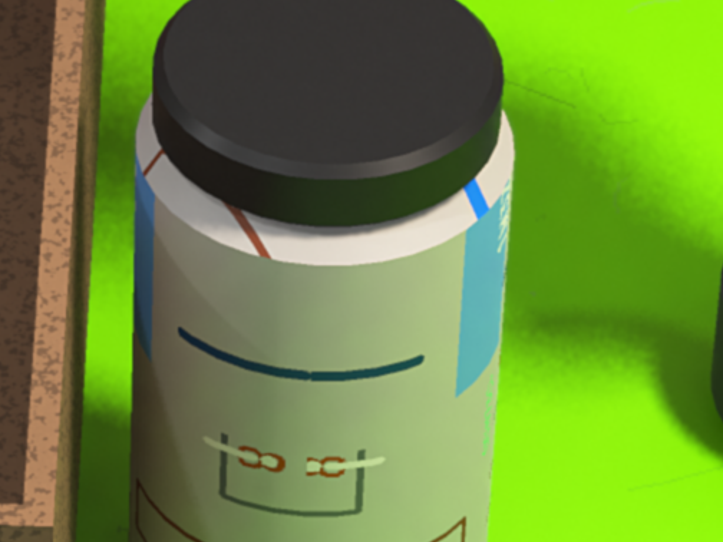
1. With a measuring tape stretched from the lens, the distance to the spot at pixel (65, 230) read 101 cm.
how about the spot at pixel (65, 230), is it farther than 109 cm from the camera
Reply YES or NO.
NO
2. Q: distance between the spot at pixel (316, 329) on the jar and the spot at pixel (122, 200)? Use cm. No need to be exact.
17
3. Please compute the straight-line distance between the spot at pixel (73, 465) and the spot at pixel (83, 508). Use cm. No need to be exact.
4
